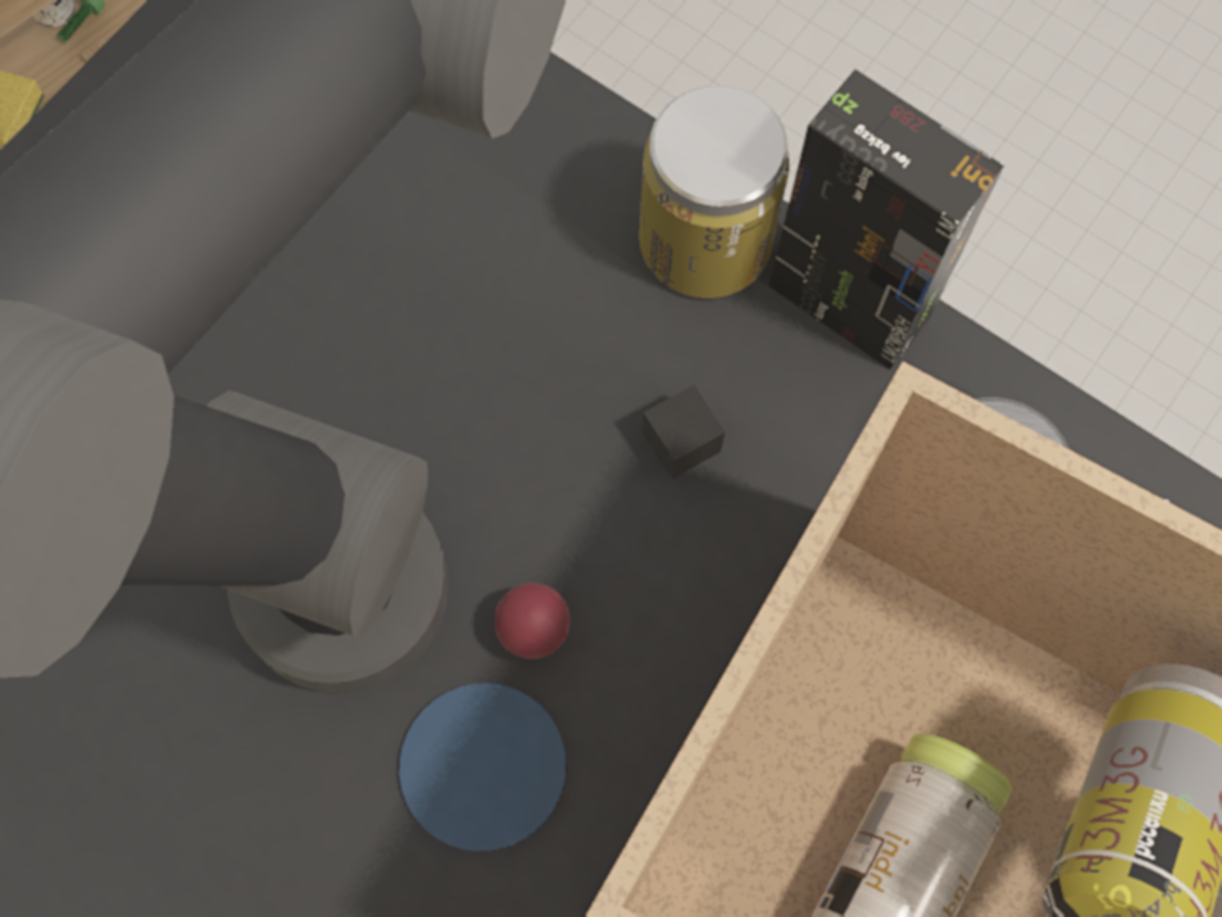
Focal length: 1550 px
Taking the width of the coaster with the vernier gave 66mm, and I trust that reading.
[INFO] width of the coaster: 66mm
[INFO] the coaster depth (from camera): 625mm
